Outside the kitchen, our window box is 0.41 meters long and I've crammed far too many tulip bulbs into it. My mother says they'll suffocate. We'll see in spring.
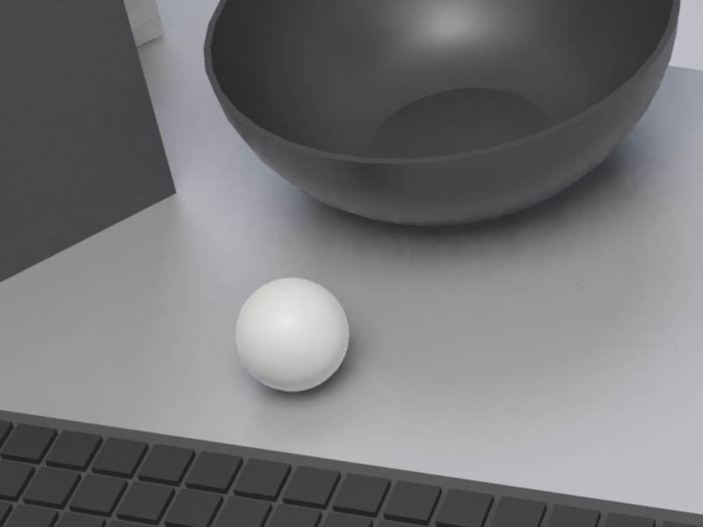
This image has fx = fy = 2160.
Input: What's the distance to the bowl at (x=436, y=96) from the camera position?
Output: 0.95 meters
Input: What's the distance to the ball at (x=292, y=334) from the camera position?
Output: 0.79 meters
